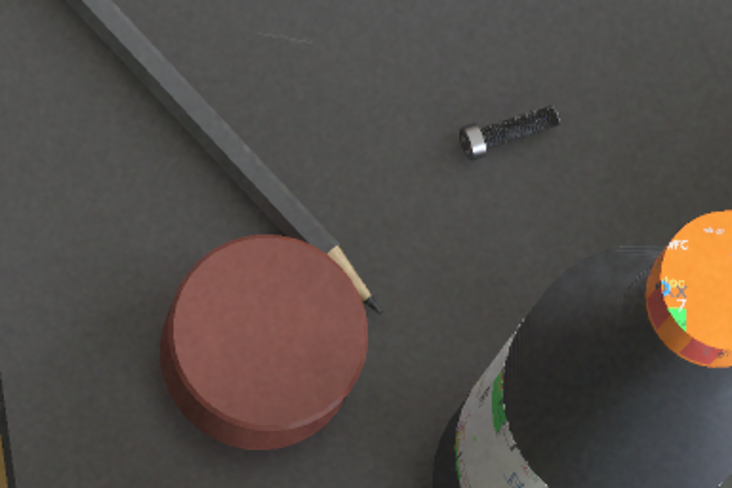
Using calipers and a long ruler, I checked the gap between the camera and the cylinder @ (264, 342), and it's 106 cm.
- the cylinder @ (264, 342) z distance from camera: 106 cm
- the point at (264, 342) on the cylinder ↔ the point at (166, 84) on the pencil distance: 7 cm
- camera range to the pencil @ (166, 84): 109 cm
